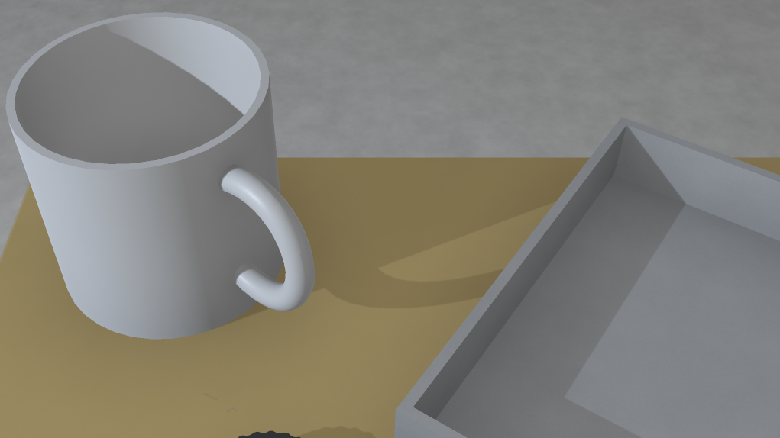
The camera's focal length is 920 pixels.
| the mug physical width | 8.4 cm |
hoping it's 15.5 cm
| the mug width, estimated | 8.4 cm |
